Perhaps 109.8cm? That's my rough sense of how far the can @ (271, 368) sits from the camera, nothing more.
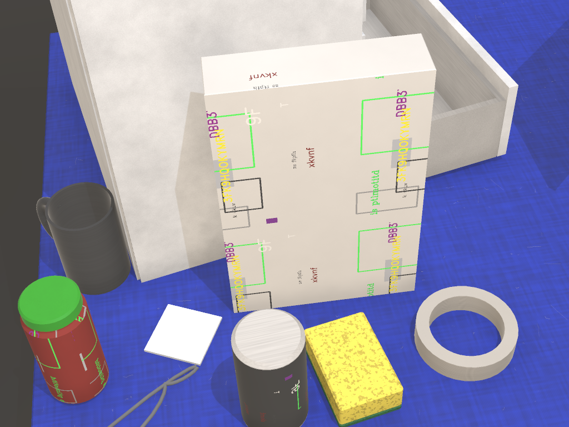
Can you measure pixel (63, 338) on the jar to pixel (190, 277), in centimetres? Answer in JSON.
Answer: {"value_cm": 21.5}
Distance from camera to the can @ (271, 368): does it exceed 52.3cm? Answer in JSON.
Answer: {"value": true}
